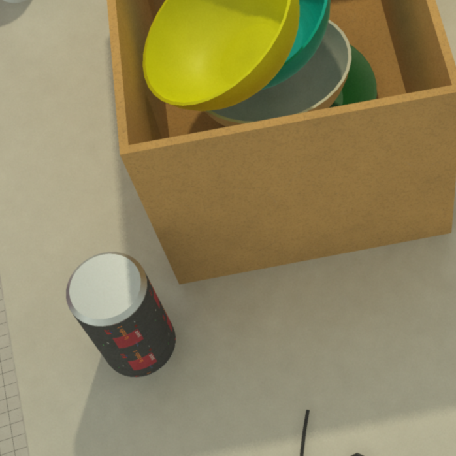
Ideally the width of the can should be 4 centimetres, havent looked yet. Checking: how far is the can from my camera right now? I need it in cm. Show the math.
Actual span: about 6.3 cm
Edge pixels: (89, 336), (155, 292)
Span in pixels = sqrt((155 - 89)^2 + (336 - 292)^2) = 79 px
Focal length: about 980 px
Distance = focal length * actual span / span in pixels = 980 * 6.3 / 79 = 78.2 cm
